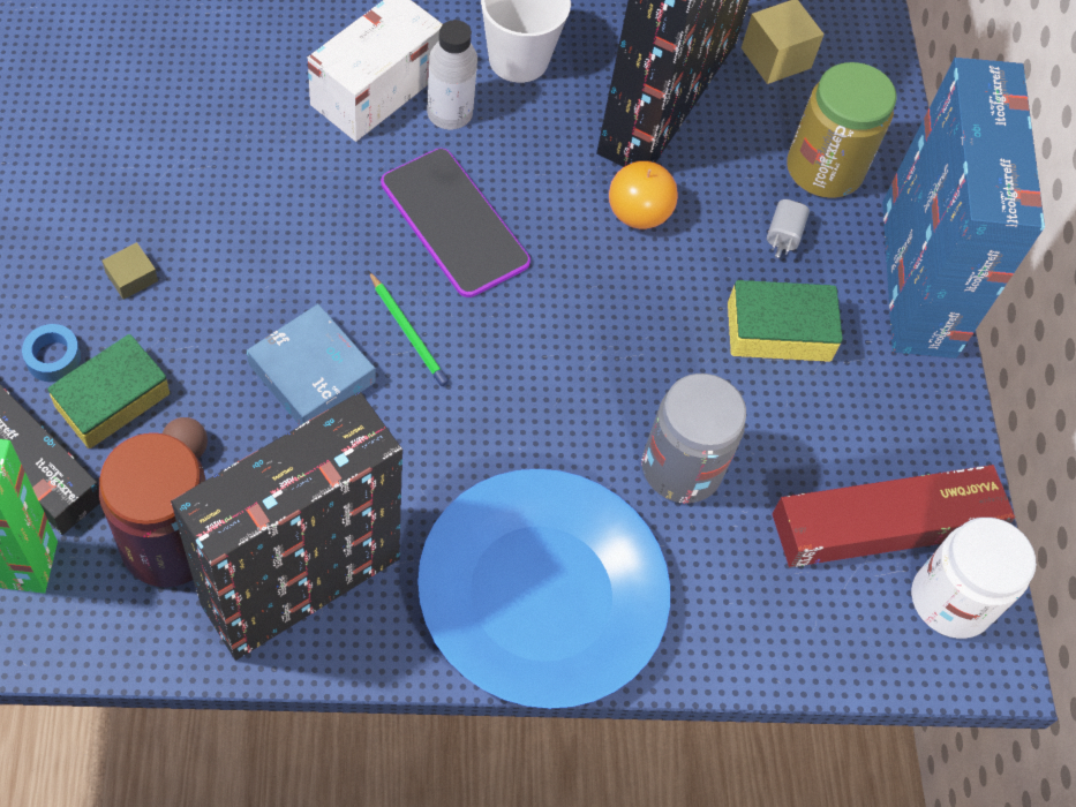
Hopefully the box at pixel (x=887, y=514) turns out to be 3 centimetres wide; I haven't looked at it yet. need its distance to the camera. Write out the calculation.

Actual size ≈ 5.6 cm
Endpoints: (888, 480), (898, 549)
Apparent size = √((898 - 888)² + (549 - 480)²) = 70 px
Focal length ≈ 1510 px
Distance from the camera = focal length · actual size / apparent size = 1510 · 5.6 / 70 = 120.8 cm
